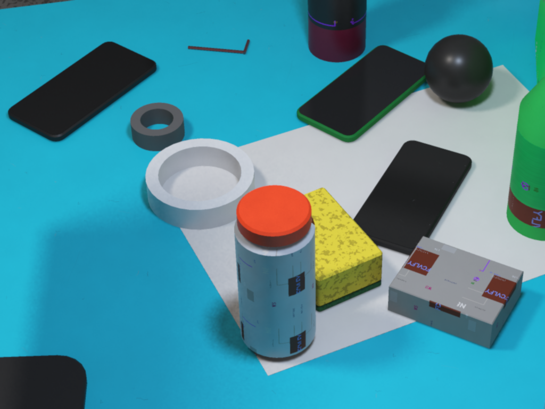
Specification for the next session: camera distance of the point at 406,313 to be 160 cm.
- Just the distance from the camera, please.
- 111.6 cm
